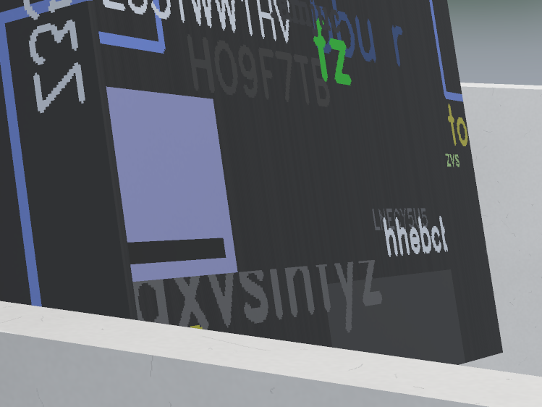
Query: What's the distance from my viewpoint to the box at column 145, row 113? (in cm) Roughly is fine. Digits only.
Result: 24
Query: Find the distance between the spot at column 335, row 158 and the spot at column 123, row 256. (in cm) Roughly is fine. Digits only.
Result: 8
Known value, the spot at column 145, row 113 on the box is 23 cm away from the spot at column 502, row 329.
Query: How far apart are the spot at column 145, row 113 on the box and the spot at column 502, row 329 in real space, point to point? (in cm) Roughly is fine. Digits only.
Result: 23
